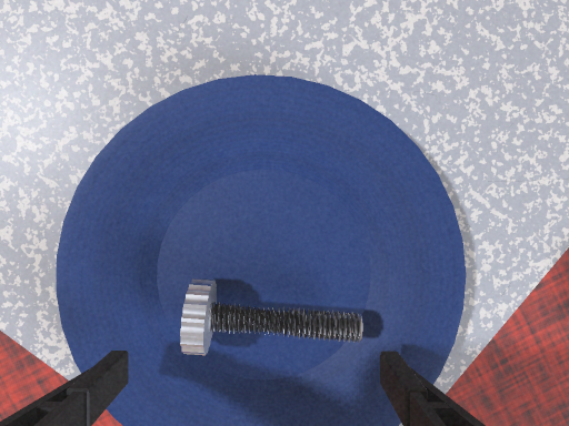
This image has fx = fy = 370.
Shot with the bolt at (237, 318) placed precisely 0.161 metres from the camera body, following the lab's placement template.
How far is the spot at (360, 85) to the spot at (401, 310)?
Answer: 0.11 metres.
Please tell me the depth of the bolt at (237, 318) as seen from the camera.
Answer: 0.161 metres.
